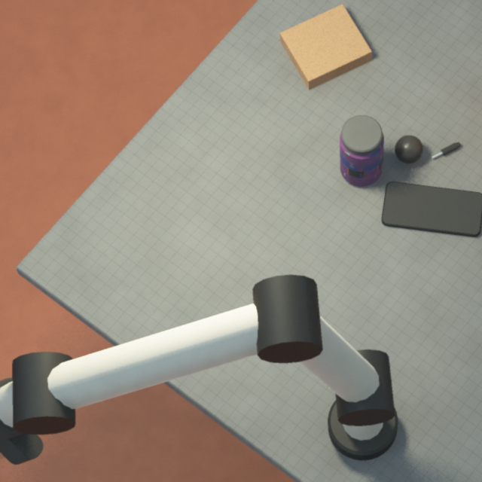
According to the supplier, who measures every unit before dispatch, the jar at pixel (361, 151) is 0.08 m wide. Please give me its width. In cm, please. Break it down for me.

Physical size ≈ 8.0 cm, as given
No estimate is needed, so the answer is 8.0 cm.
